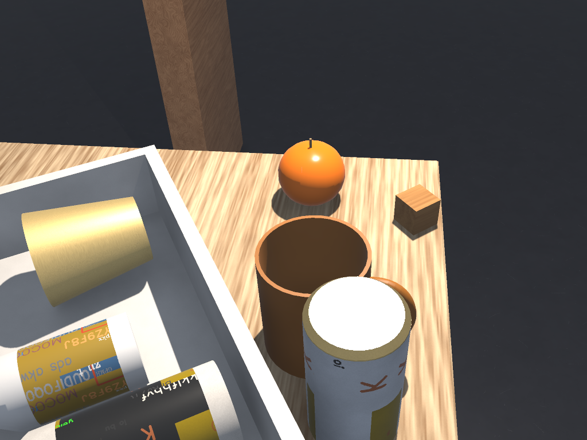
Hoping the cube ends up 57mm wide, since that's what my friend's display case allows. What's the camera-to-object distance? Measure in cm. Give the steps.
Physical size: about 4.8 cm
Edge pixels: (395, 219), (438, 198)
Size in the image = sqrt((438 - 395)^2 + (219 - 198)^2) = 48 px
Focal length: about 610 px
Depth = focal length * physical size / size in the image = 610 * 4.8 / 48 = 61.0 cm
